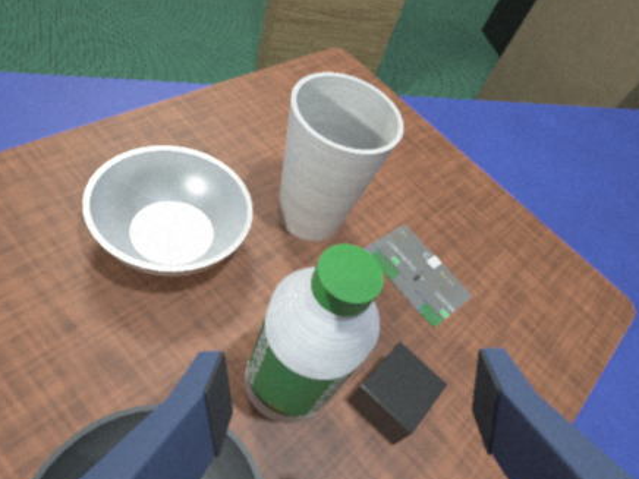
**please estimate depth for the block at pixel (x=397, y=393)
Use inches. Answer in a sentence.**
The z-distance from the camera to the block at pixel (x=397, y=393) is 11.3 in.

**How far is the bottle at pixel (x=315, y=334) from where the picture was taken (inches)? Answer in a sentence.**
In camera coordinates, the bottle at pixel (x=315, y=334) has a depth of 8.3 in.

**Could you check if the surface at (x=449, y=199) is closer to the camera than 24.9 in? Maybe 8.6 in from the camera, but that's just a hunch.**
Yep.

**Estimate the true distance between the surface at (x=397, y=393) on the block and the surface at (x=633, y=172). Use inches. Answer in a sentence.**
The surface at (x=397, y=393) on the block and the surface at (x=633, y=172) are 19.2 in apart.

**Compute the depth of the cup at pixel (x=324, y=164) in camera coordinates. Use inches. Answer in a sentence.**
The range from the camera to the cup at pixel (x=324, y=164) is 11.8 in.

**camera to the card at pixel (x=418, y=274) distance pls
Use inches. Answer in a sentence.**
The z-distance from the camera to the card at pixel (x=418, y=274) is 15.2 in.

